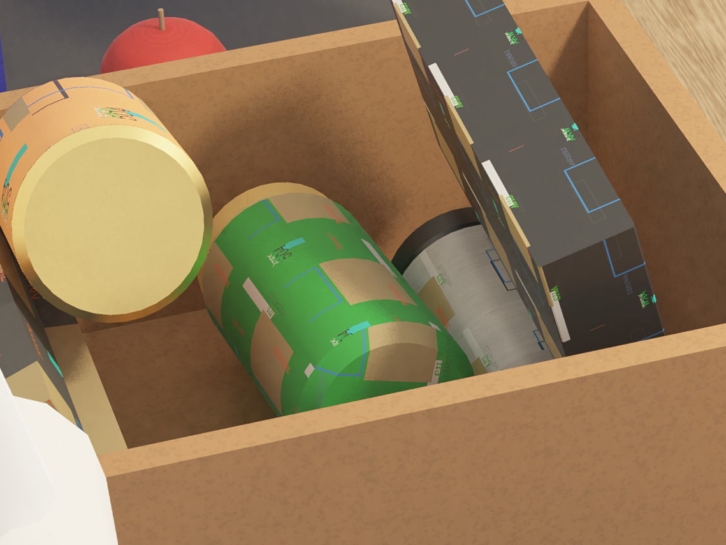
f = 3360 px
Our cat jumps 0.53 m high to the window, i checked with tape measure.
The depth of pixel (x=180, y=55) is 1.512 m.
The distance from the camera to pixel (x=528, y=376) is 1.192 m.
